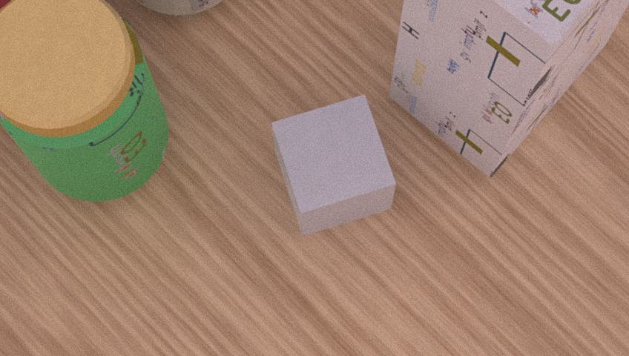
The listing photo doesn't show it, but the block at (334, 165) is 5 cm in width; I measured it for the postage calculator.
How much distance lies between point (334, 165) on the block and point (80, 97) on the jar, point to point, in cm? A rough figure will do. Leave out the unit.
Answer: 13
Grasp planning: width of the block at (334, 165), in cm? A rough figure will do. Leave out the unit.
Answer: 5
